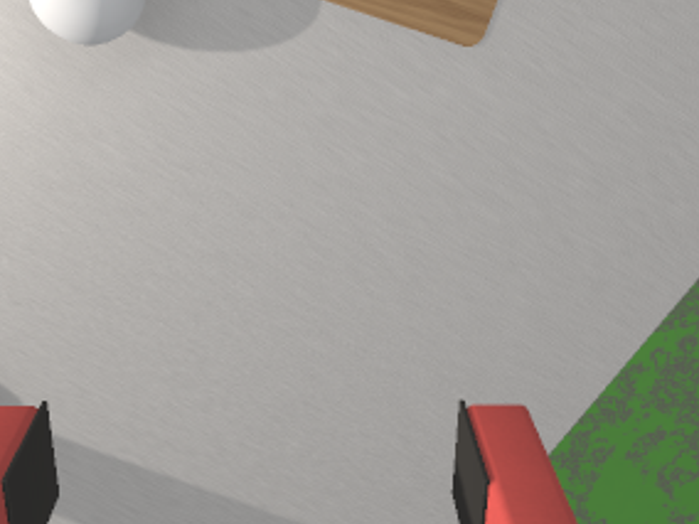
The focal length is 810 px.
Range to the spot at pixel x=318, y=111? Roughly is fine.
17 in.

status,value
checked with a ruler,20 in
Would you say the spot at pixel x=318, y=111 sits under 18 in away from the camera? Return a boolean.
False

